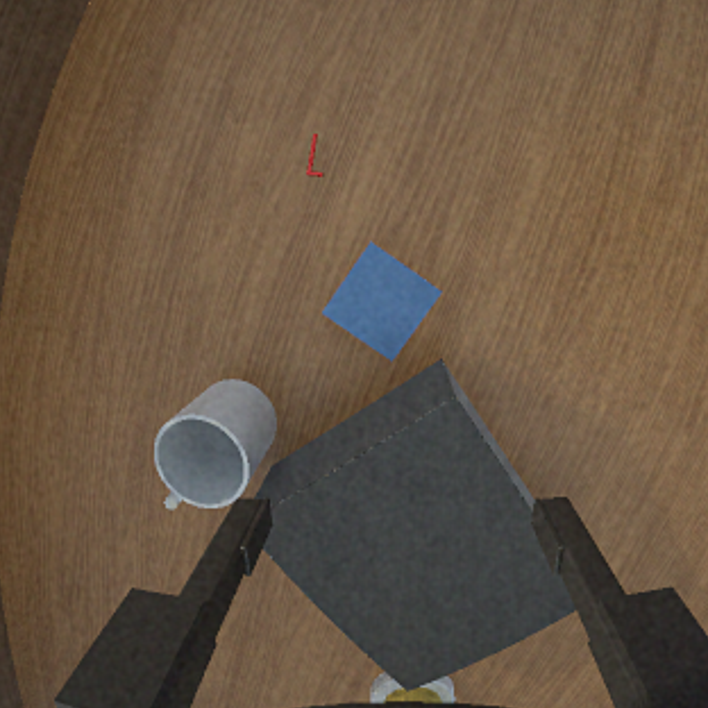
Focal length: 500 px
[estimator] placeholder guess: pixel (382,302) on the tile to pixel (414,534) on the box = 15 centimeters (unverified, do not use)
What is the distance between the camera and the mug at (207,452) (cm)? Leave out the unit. 39.7
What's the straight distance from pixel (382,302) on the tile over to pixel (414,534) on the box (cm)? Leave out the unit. 16.8
